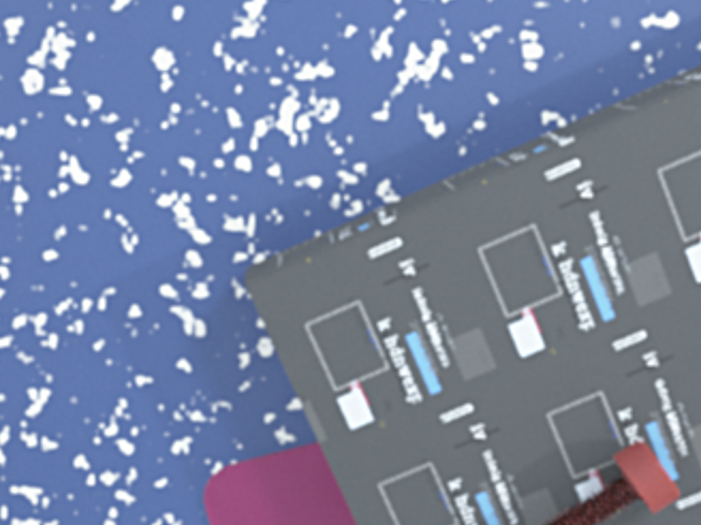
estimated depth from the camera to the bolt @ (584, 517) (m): 0.321
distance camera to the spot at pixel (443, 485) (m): 0.331
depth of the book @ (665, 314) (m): 0.325
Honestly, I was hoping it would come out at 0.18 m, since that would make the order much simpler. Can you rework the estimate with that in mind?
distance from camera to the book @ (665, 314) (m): 0.325
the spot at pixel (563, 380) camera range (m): 0.327
